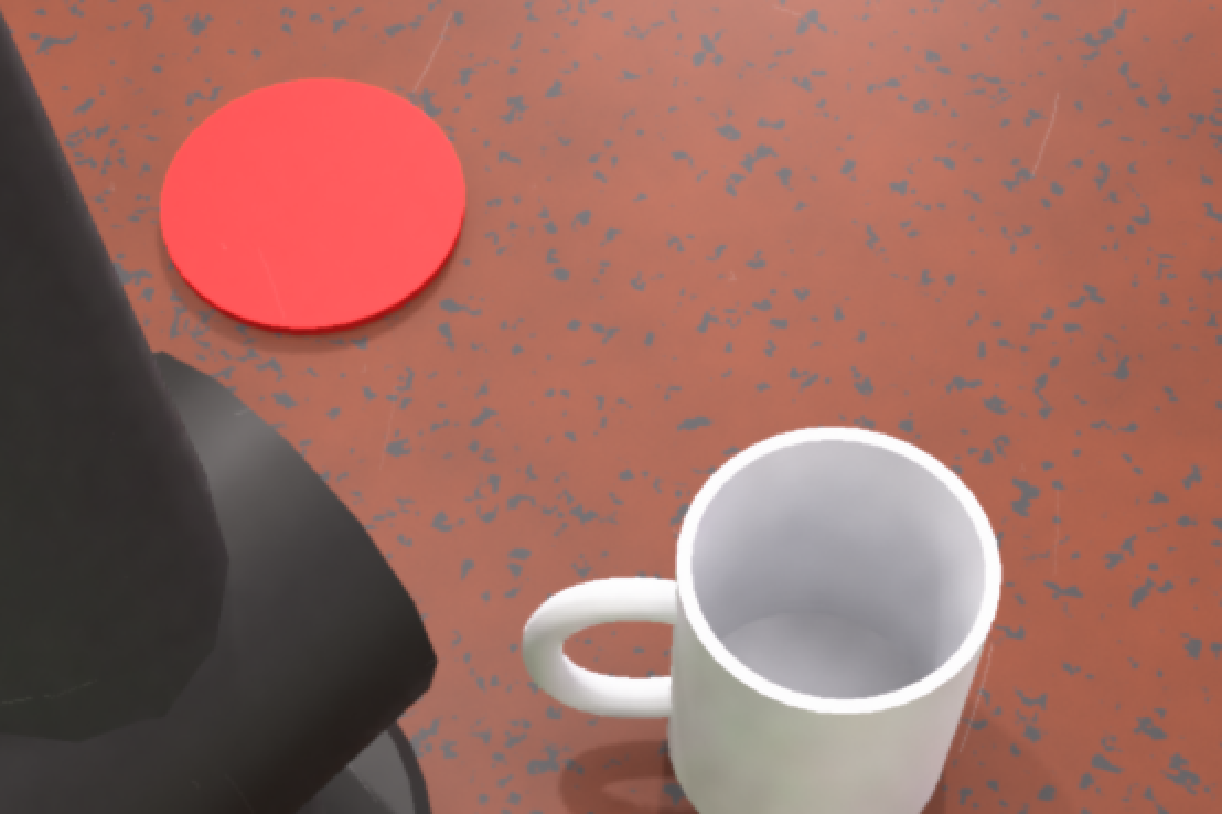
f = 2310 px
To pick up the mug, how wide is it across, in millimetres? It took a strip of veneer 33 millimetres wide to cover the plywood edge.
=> 84 millimetres
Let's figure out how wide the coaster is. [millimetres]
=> 89 millimetres
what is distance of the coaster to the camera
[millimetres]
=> 679 millimetres
